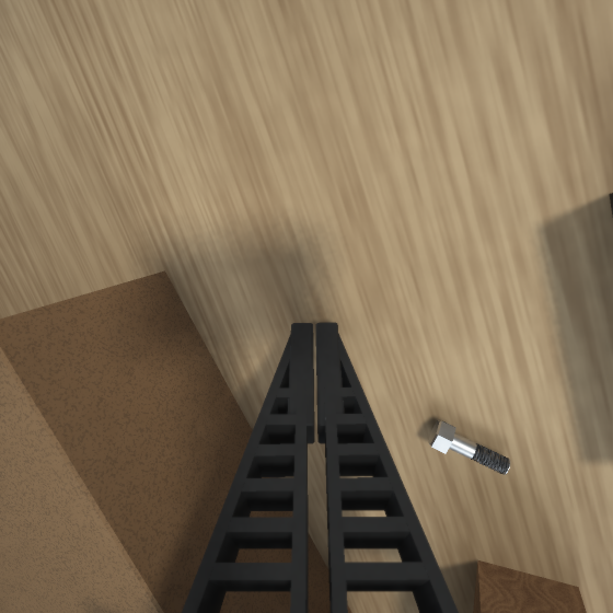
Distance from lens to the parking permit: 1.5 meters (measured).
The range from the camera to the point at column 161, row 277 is 0.15 meters.
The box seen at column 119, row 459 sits 0.11 meters from the camera.
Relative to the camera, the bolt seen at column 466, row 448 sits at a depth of 0.12 meters.
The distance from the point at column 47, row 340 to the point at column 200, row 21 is 0.11 meters.
